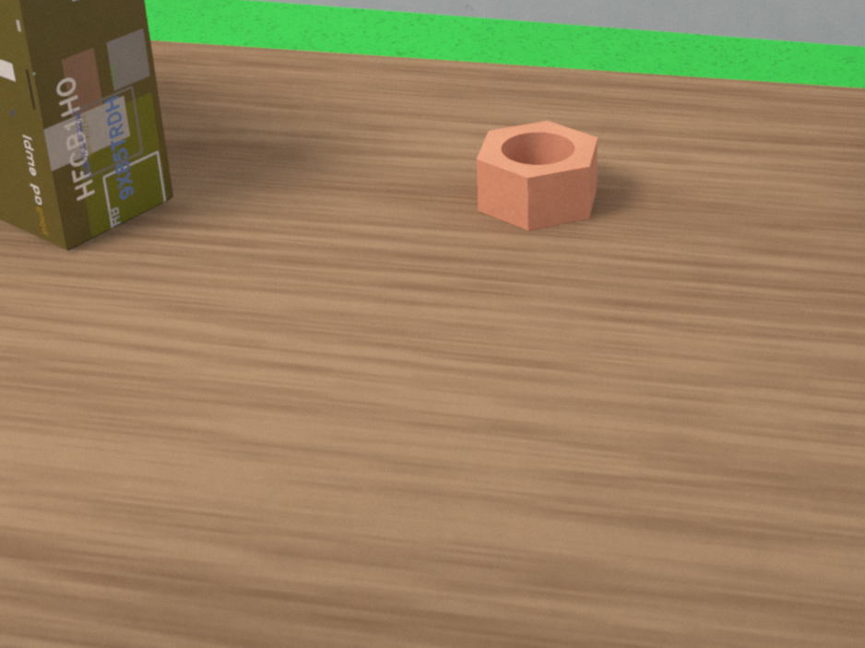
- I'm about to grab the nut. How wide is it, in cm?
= 2.7
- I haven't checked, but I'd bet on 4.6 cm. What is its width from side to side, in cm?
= 2.7
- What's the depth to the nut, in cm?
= 32.7
